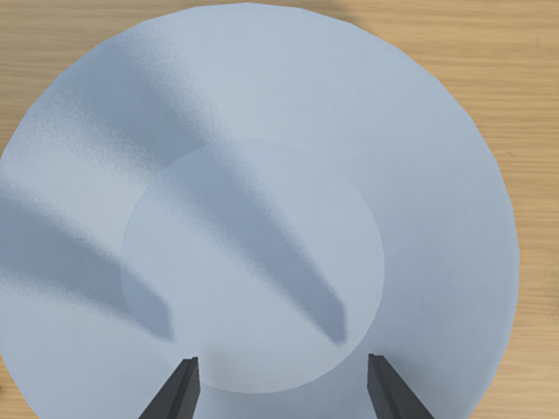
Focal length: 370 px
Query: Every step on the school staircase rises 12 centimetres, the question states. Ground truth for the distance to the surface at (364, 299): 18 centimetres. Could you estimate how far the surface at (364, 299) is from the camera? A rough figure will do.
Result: 18 centimetres
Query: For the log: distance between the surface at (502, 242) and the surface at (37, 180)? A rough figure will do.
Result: 19 centimetres
